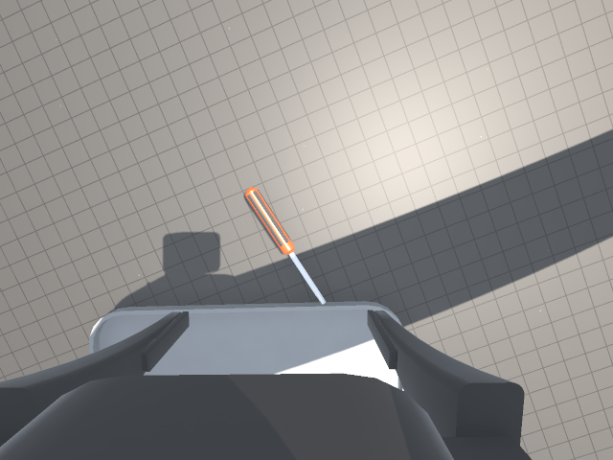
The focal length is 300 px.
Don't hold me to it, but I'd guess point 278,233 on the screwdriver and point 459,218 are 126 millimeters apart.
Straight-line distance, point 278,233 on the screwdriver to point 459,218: 165 millimeters.
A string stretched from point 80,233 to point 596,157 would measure 476 millimeters.
